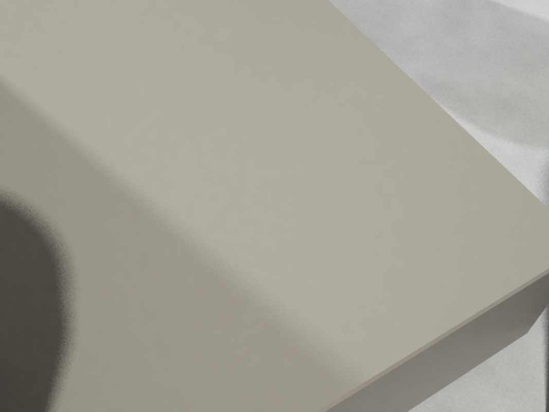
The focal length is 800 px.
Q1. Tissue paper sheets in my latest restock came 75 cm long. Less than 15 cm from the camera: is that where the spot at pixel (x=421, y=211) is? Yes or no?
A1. no

